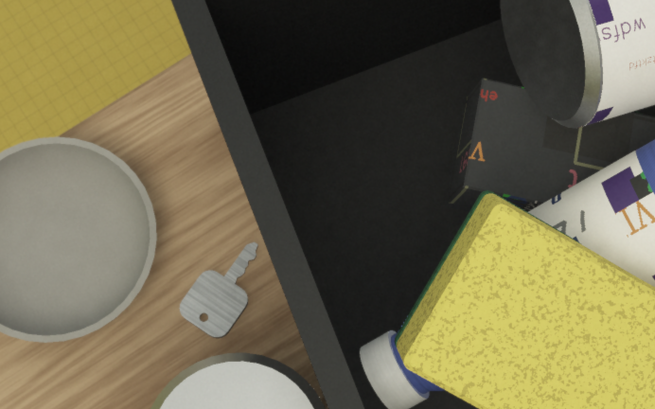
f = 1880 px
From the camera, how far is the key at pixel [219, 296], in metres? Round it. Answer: 0.84
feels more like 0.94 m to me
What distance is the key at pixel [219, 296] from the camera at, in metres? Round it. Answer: 0.84
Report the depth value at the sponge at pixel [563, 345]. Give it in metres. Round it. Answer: 0.66
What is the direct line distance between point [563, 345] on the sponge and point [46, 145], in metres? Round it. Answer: 0.29
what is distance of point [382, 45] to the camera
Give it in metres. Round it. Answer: 0.84
